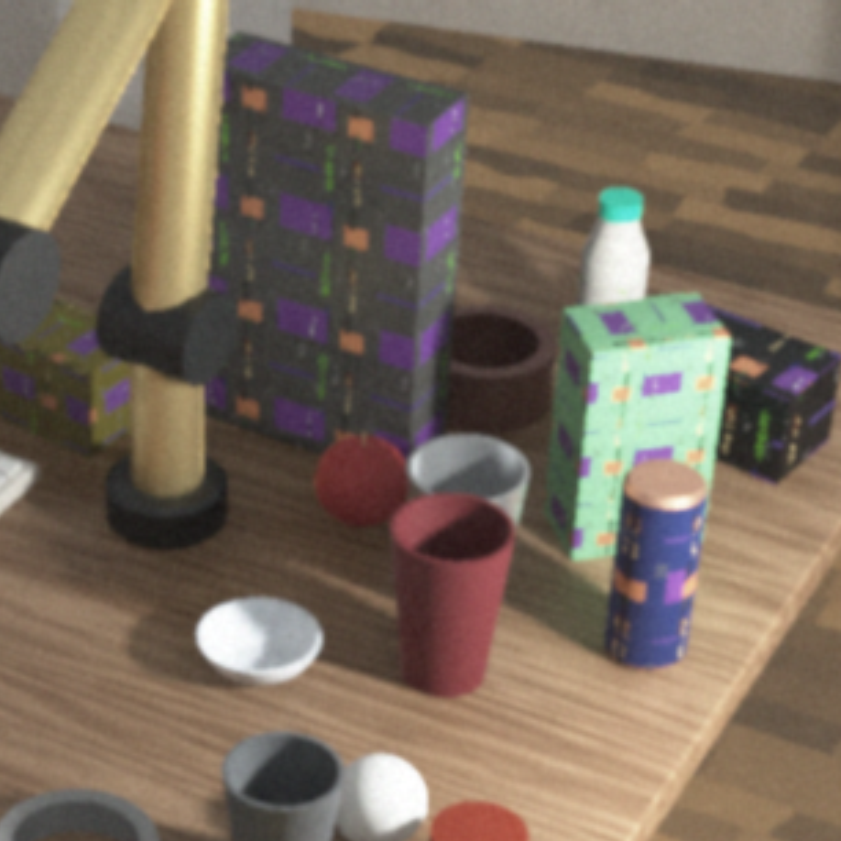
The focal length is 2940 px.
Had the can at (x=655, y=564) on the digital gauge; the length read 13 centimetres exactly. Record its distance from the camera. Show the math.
True size = 13.0 cm (from the question)
Opposite edges: (642, 669), (668, 459)
Size in the image = √((668 − 642)² + (669 − 459)²) = 212 px
Distance from the camera = focal length × true size / size in the image = 2940 × 13.0 / 212 = 180.3 cm
